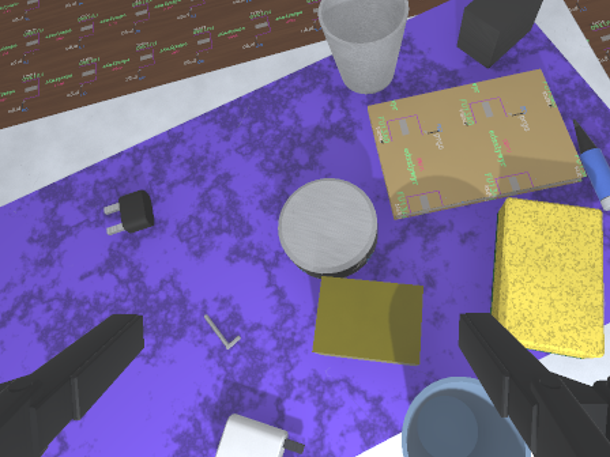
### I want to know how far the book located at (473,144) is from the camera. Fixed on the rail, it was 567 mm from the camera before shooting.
567 mm

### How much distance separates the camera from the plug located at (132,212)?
609 mm

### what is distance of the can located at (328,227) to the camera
534 mm

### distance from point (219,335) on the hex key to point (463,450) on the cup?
296 mm

